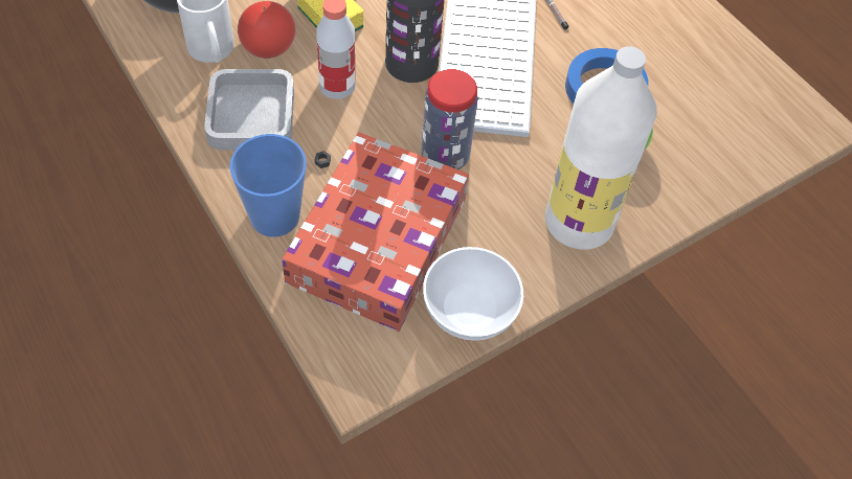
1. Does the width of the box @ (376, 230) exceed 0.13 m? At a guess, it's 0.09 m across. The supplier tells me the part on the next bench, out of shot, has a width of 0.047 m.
Yes
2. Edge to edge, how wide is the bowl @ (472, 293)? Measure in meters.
0.11 m wide.
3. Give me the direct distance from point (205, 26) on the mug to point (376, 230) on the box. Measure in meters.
Around 0.39 m, point to point.
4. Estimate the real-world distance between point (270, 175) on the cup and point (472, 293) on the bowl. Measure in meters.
My estimate is 0.29 m.
